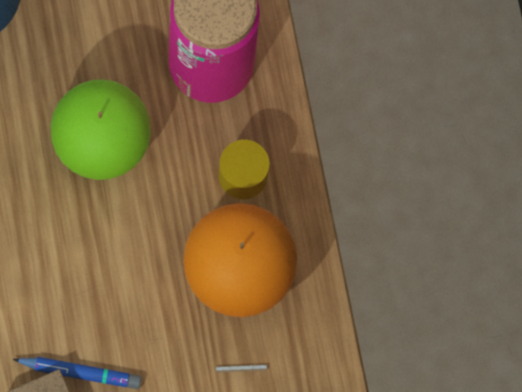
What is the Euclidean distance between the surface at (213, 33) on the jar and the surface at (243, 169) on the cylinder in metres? It's about 0.13 meters.
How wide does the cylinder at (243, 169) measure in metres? Around 0.04 meters, I'd say.
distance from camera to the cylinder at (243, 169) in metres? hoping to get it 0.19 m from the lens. Estimated at 2.53 meters.
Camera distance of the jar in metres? Its depth is about 2.45 meters.
